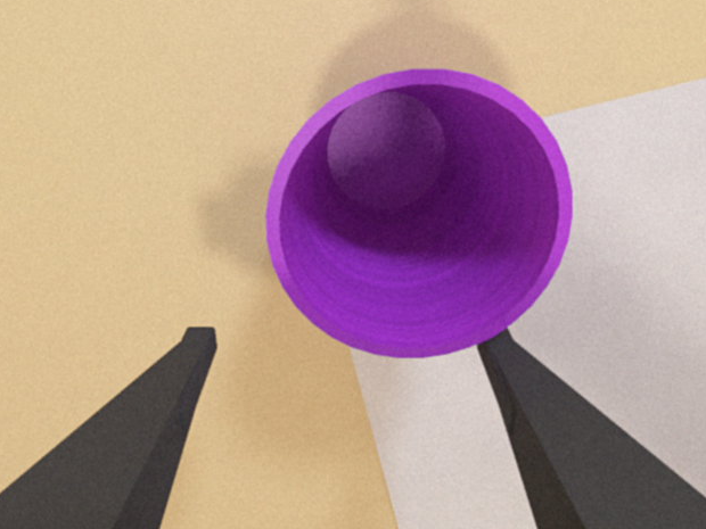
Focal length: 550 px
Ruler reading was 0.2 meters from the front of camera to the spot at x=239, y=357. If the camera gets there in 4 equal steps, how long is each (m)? 0.05 meters.
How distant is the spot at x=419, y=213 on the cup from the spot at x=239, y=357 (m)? 0.085 meters.
